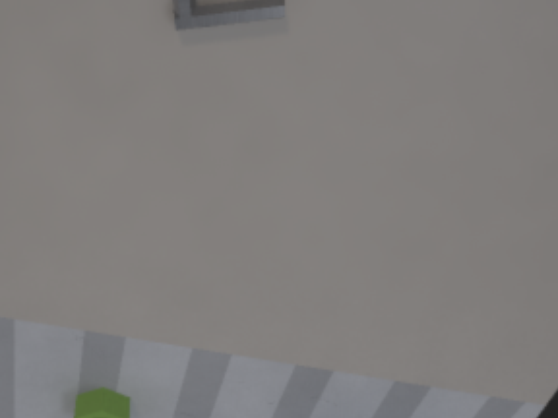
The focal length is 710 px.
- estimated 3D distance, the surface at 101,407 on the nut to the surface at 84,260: 8 cm.
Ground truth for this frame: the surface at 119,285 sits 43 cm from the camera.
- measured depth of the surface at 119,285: 43 cm.
